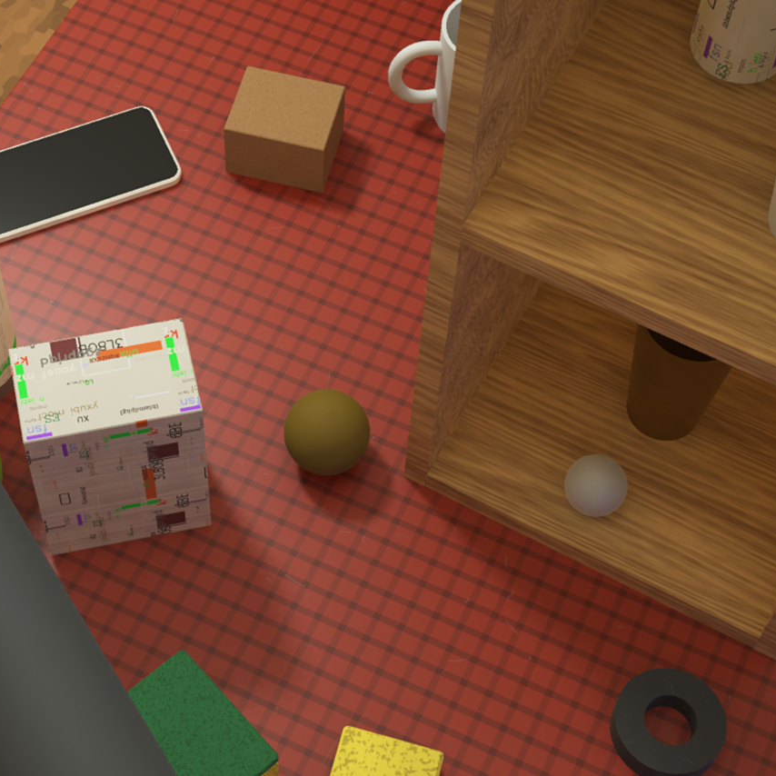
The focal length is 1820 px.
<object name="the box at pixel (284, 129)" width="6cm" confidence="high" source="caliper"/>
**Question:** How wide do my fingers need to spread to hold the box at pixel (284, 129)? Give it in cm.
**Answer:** No need to estimate: it's 6cm.

